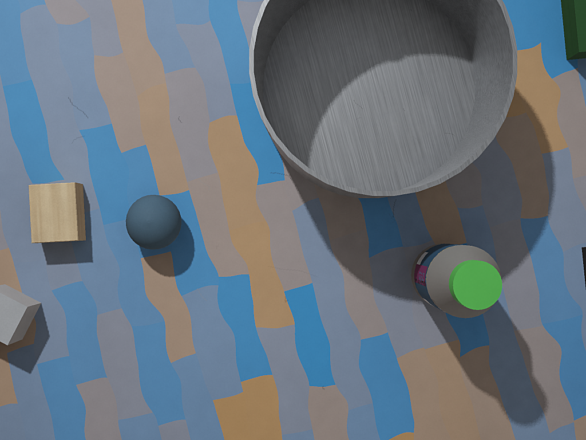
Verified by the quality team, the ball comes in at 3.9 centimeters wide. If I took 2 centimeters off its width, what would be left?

1.9 centimeters.

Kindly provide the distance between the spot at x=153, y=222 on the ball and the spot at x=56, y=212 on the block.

Roughly 7.6 centimeters.

